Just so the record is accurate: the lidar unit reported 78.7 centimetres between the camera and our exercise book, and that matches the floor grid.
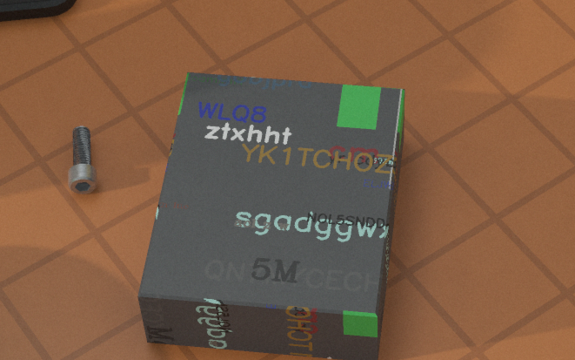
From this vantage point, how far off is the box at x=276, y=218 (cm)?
roughly 51.6 centimetres

